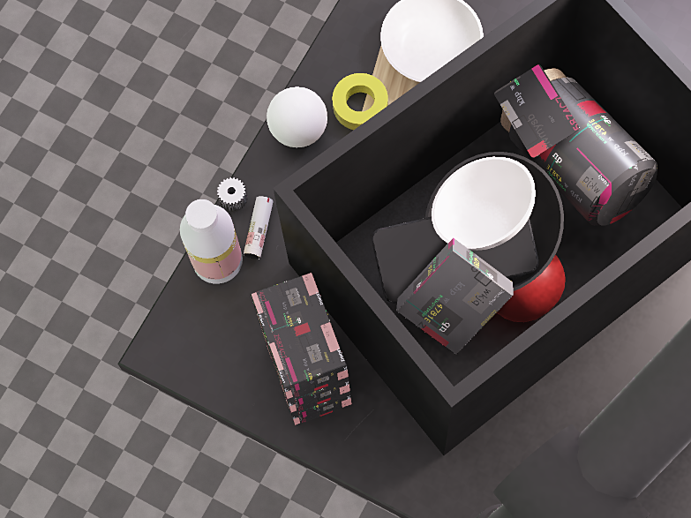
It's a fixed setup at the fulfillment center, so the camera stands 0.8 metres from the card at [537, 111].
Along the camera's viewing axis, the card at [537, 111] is 0.8 metres out.
